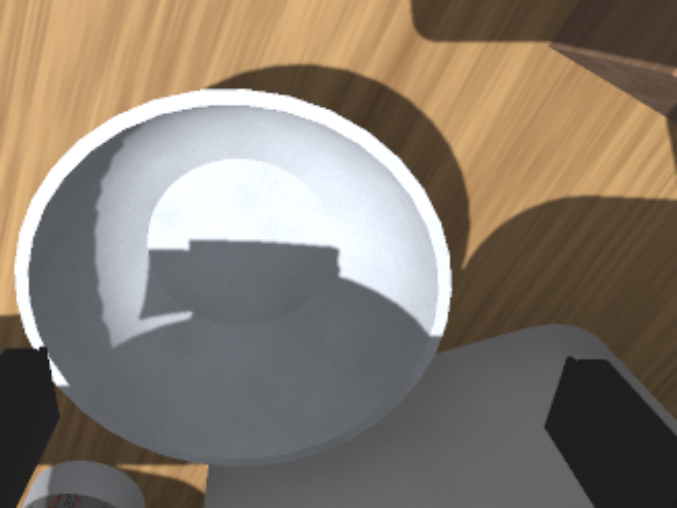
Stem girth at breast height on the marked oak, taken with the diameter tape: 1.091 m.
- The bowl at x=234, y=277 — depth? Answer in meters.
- ~0.163 m
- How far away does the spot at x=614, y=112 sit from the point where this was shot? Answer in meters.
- ~0.161 m
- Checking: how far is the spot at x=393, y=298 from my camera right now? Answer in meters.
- ~0.153 m
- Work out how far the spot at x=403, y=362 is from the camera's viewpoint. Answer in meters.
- ~0.147 m
